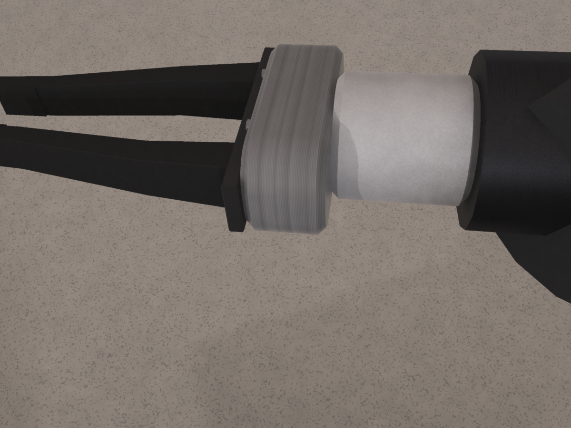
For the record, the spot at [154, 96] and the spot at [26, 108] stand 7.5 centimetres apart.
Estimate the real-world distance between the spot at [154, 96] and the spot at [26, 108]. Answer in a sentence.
It comes to 7.5 centimetres.
